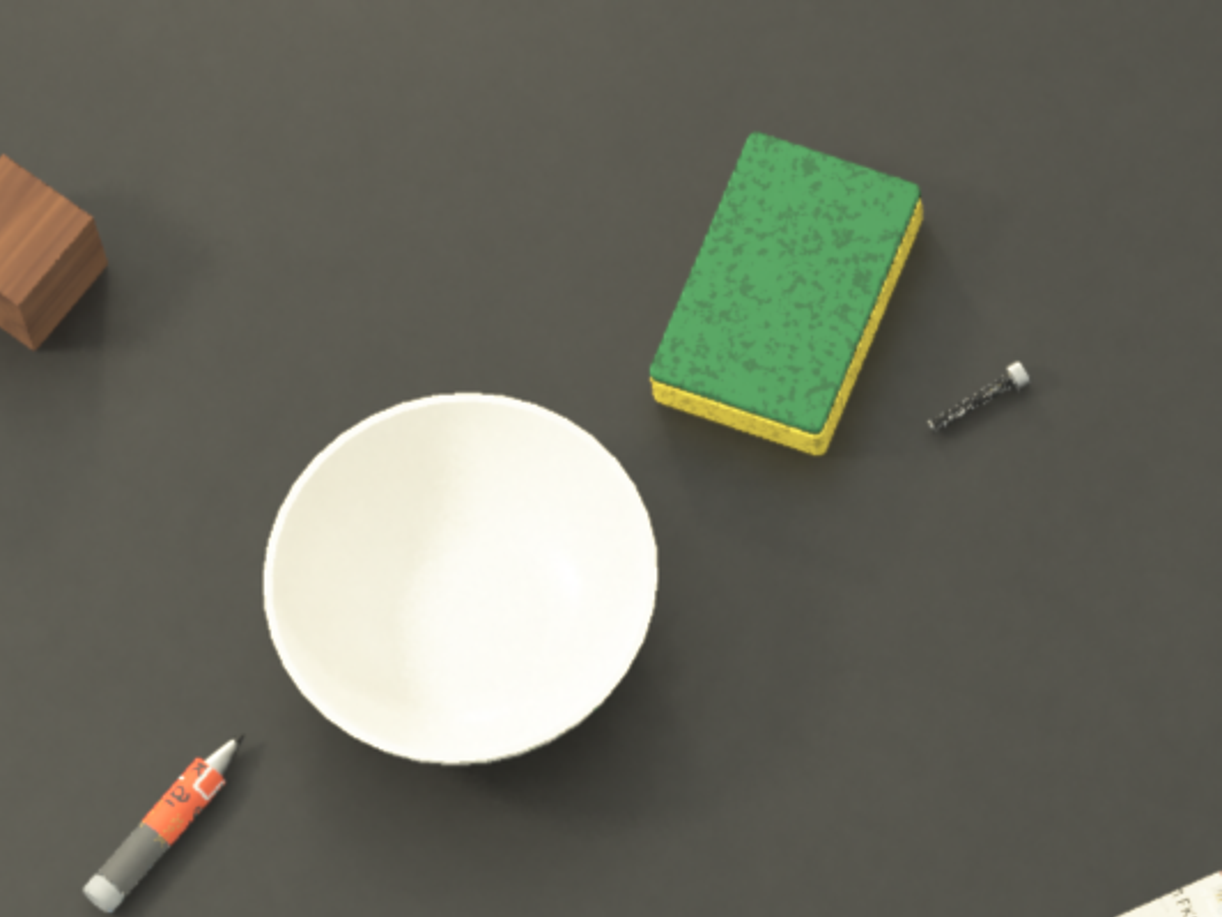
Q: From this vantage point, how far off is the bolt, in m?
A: I'd estimate 3.3 meters.
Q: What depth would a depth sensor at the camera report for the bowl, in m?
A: Somewhere near 3.31 meters.
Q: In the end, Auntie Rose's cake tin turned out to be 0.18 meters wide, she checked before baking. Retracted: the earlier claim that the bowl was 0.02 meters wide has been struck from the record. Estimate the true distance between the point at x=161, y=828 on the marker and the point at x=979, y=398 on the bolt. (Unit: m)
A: Around 0.37 meters, point to point.
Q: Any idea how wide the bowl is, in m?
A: The bowl: about 0.15 meters.
